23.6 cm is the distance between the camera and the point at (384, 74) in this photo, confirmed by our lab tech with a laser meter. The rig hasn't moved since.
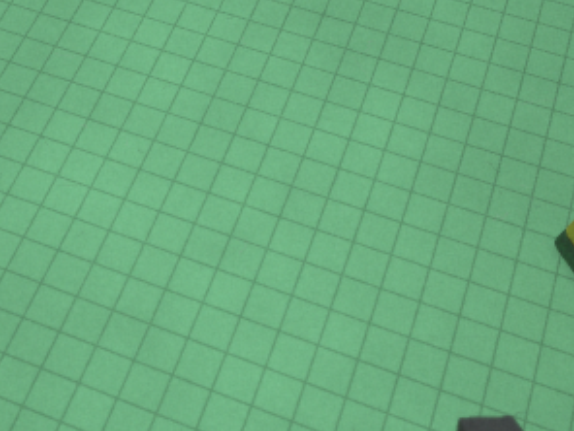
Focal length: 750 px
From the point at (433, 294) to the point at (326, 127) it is 5.8 cm.
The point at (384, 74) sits 23.6 cm from the camera.
